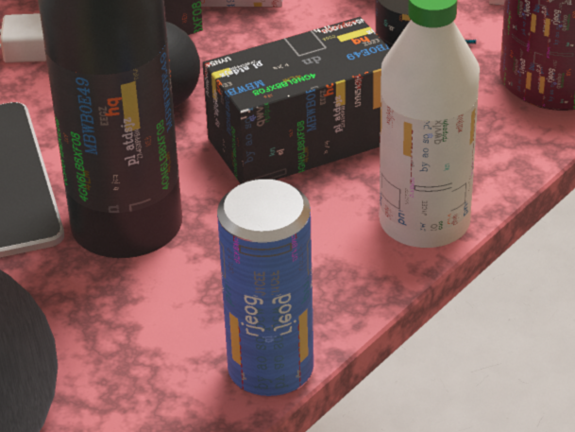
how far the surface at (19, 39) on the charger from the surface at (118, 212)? About 242 mm
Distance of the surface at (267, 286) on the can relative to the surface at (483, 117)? About 331 mm
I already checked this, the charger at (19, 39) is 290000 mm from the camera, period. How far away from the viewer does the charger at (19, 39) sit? It looks closer to 1289 mm, so I'd double-check that 290000 mm.
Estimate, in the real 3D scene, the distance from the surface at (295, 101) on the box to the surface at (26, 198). About 196 mm
